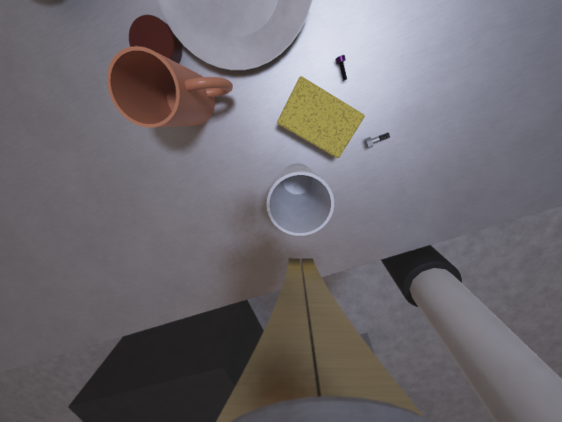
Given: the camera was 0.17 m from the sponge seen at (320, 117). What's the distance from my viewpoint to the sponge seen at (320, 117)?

0.17 m

